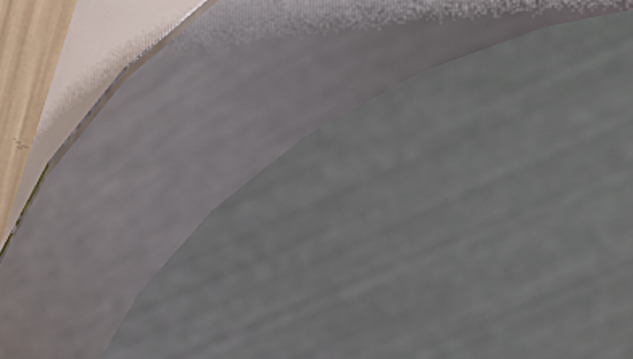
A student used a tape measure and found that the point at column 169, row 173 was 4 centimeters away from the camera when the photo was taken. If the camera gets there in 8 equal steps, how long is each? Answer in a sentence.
That would be 0.5 centimeters.

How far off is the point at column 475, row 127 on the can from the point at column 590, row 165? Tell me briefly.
Straight line: 0.4 centimeters.

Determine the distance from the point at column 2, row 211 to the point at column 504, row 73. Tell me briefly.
16.1 centimeters

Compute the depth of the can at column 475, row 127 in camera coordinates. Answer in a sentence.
The depth is 3.8 centimeters.

